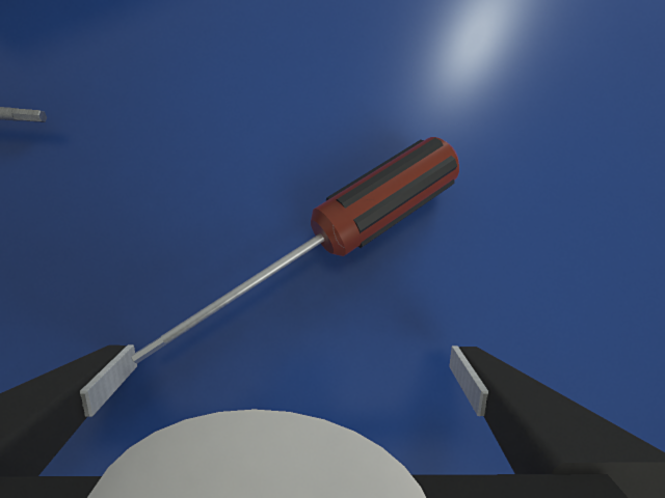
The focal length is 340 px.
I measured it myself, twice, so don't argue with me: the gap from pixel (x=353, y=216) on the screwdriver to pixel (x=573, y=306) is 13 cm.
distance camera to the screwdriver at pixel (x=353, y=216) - 16.1 cm
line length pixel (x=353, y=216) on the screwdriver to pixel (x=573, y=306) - 13 cm
